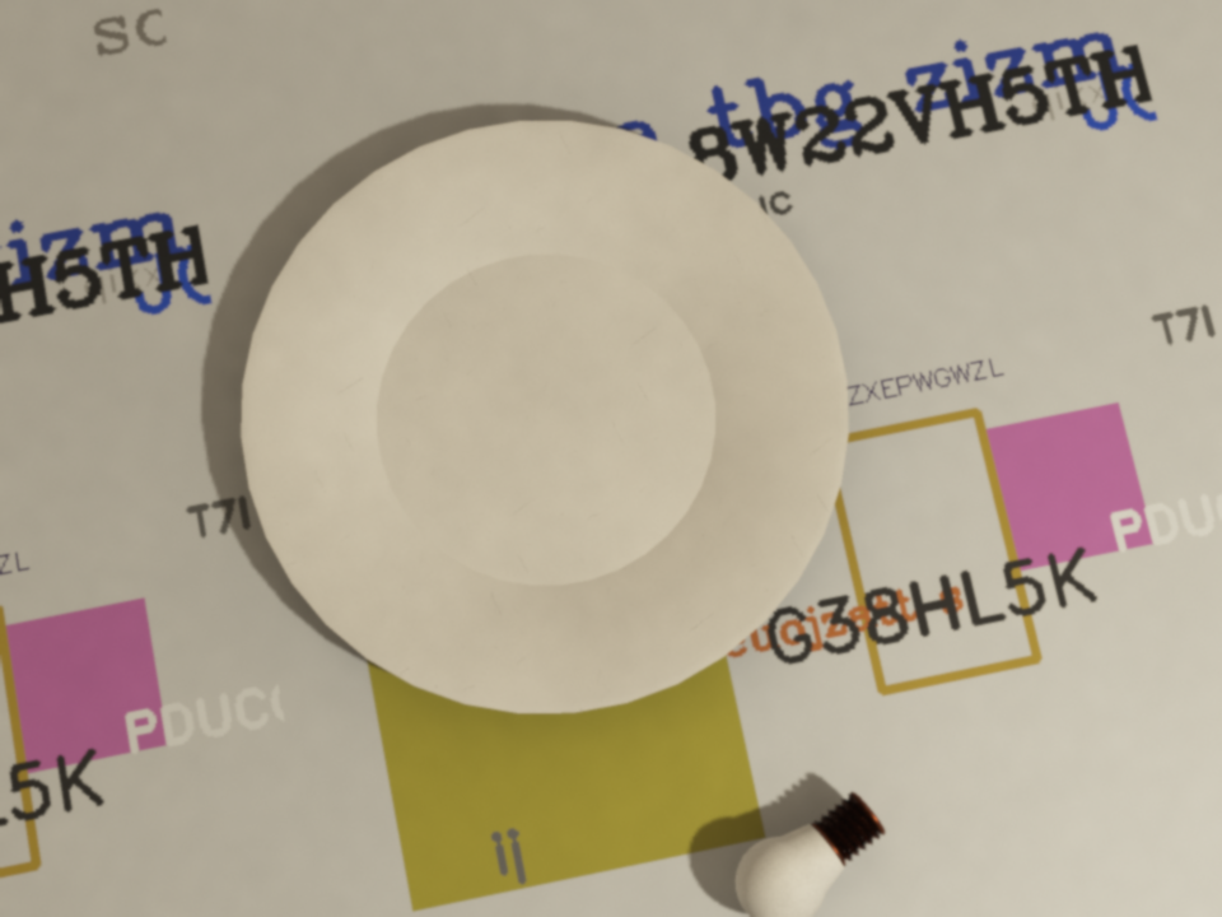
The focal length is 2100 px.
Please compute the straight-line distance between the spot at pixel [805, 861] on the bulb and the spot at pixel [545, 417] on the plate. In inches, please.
6.4
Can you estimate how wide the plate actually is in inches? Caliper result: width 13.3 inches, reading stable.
13.3
